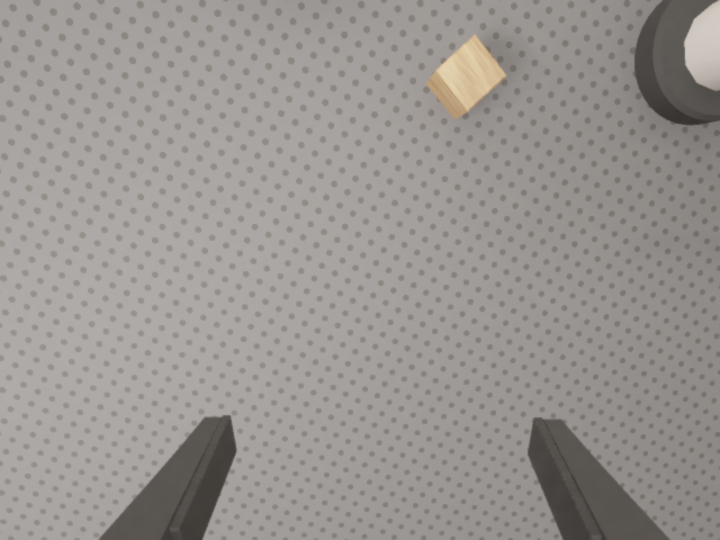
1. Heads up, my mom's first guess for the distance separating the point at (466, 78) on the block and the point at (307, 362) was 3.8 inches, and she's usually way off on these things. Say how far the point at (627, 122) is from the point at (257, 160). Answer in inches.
10 inches
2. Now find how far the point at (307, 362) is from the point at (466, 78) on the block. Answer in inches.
8.4 inches
